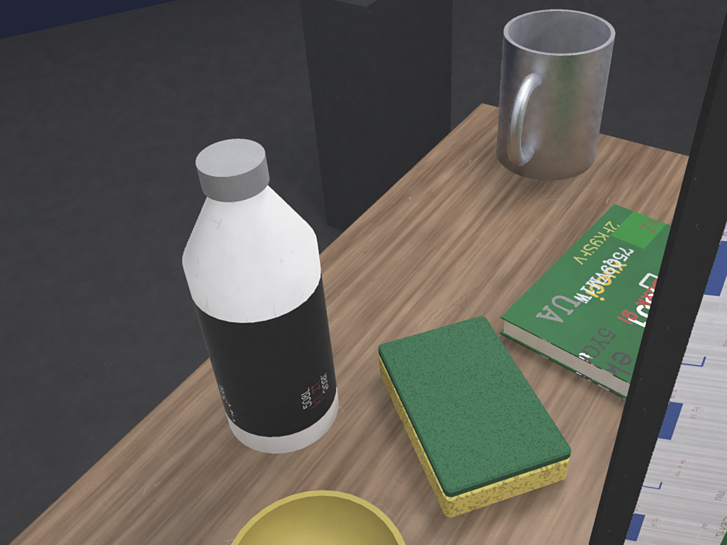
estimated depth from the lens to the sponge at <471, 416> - 15 inches
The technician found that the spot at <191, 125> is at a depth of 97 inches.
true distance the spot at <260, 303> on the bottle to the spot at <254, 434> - 4 inches
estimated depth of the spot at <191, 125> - 97 inches
